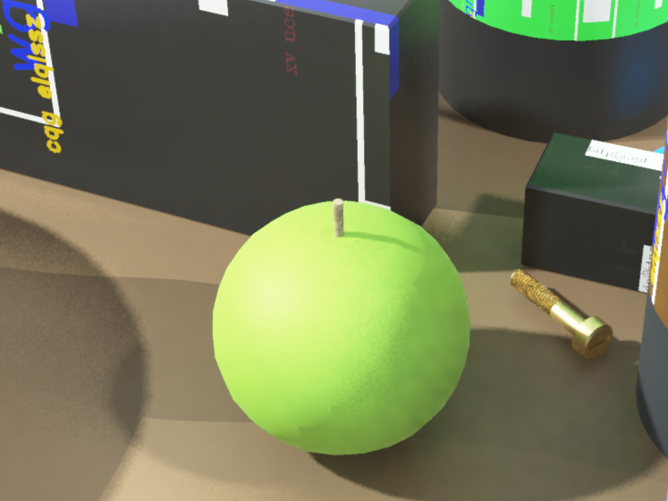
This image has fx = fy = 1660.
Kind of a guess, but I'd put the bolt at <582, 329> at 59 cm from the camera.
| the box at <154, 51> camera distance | 48 cm. |
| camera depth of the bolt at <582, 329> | 46 cm. |
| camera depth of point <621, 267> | 48 cm. |
